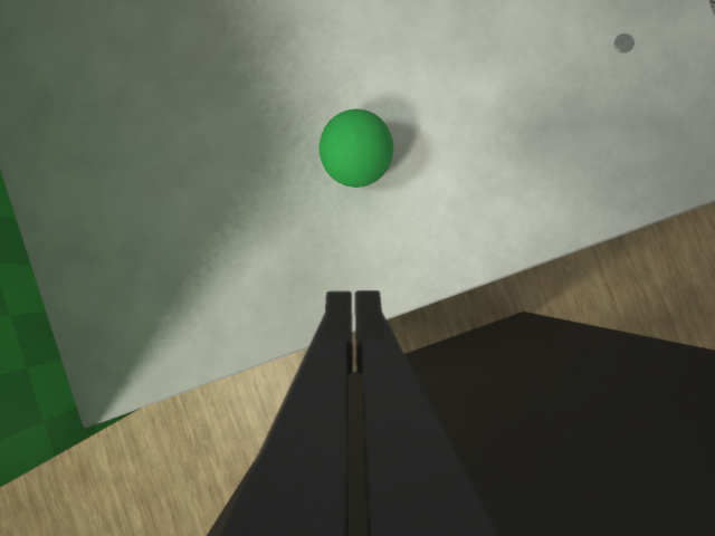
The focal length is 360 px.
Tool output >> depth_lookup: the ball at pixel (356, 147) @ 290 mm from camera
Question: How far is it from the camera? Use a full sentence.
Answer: The ball at pixel (356, 147) has a depth from the camera of 290 mm.

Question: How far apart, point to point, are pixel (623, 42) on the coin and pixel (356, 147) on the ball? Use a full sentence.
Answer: A string stretched from pixel (623, 42) on the coin to pixel (356, 147) on the ball would measure 296 mm.

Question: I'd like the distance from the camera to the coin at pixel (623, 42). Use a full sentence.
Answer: The camera is separated from the coin at pixel (623, 42) by 350 mm.

